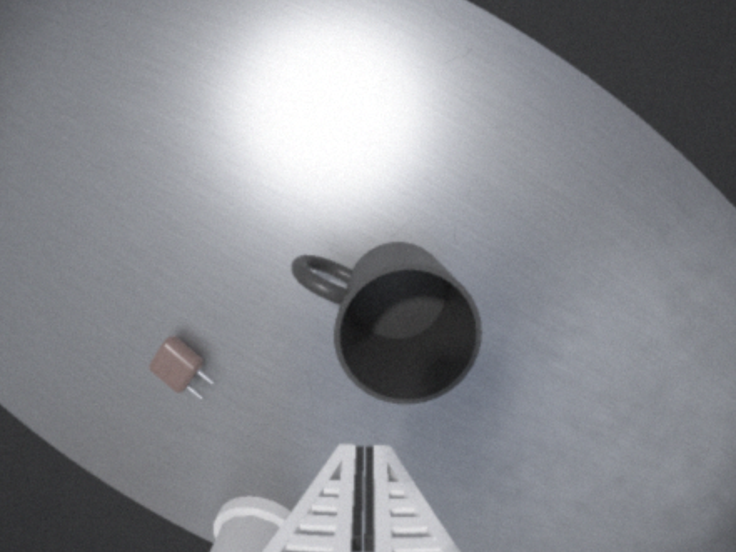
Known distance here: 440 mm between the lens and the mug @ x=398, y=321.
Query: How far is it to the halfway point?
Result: It works out to 220 mm.
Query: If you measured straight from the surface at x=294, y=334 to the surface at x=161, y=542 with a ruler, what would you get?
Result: Straight line: 1767 mm.
